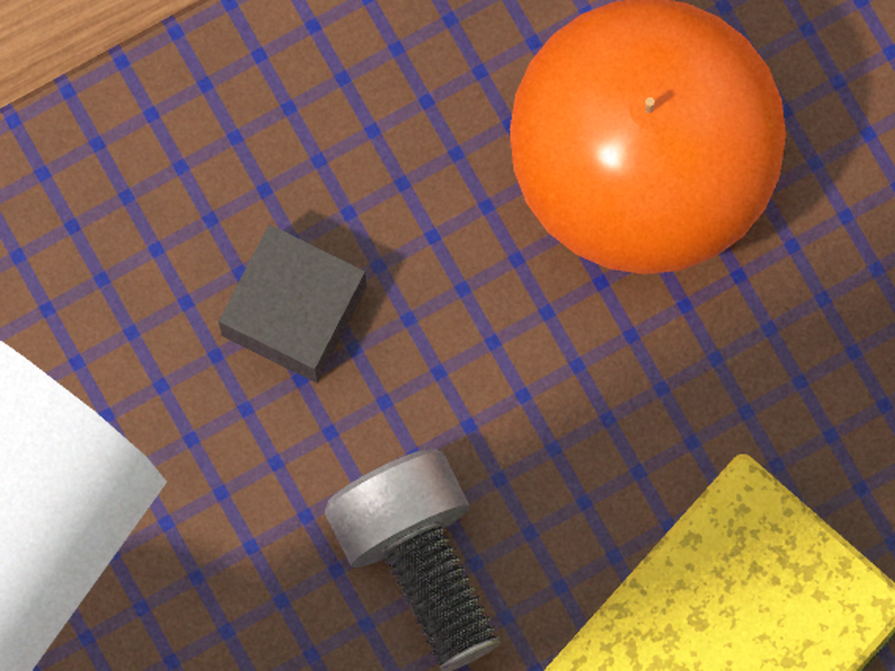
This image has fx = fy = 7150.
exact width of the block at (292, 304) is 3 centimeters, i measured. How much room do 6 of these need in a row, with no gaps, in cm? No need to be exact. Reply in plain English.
That comes to 18 centimeters.
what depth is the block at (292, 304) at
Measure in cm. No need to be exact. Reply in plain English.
It's 186 centimeters away.
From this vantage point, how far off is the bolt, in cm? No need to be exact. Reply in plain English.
The depth is 185 centimeters.
